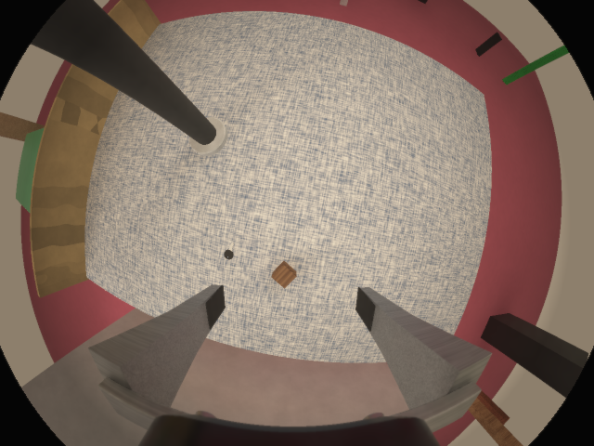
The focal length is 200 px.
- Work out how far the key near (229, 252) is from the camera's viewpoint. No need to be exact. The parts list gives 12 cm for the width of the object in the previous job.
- 41 cm
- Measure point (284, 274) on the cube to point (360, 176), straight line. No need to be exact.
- 26 cm
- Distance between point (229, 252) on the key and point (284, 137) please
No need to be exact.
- 27 cm
